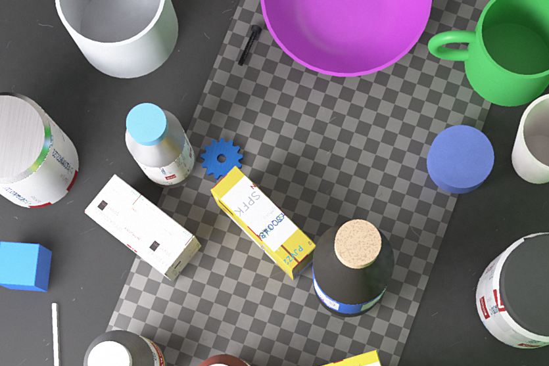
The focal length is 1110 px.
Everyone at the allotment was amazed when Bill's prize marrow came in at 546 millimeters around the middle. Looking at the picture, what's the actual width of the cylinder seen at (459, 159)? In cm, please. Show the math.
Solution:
Depth ≈ 94.1 cm
Opposite edges: (431, 145), (489, 173)
Size in the image = √((489 - 431)² + (173 - 145)²) = 64 px
Physical size = depth × size in the image / focal length = 94.1 × 64 / 1110 = 5.4 cm
